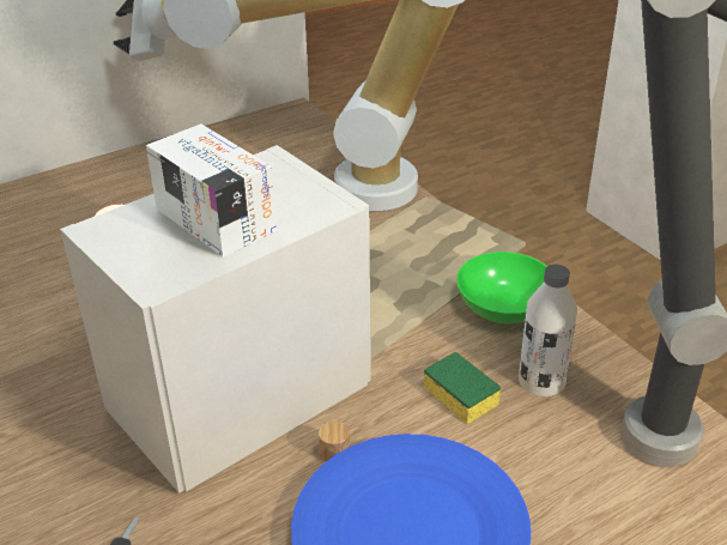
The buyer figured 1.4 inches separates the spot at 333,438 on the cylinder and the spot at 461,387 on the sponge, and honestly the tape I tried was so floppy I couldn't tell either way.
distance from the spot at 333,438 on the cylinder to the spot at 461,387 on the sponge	7 inches
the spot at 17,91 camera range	61.4 inches
